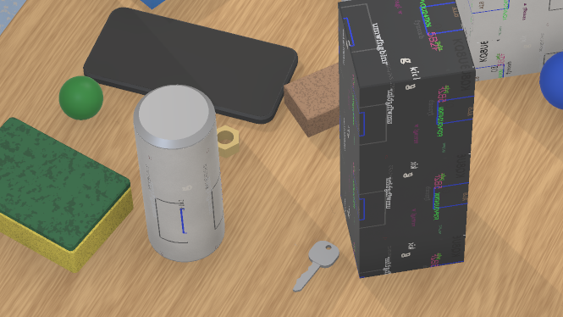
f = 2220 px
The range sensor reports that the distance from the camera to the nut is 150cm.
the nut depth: 150cm
